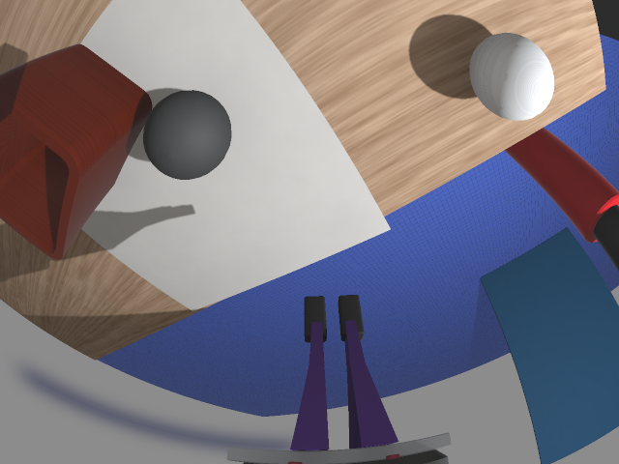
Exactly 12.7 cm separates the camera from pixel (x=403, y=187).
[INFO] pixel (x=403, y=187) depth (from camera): 12.7 cm
